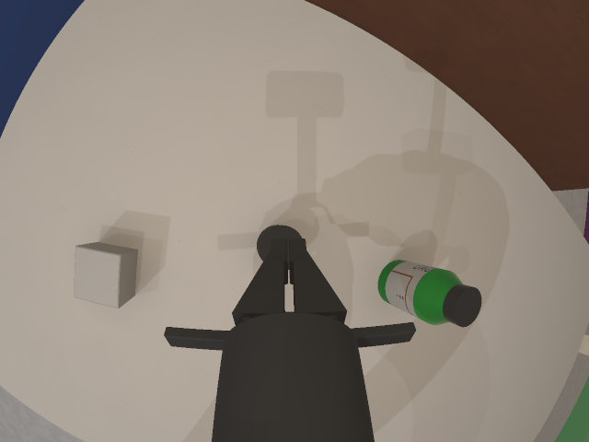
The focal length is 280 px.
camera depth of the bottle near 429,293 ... 189 millimetres
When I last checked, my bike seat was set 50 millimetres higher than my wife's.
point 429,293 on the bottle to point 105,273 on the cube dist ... 240 millimetres
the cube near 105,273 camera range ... 171 millimetres
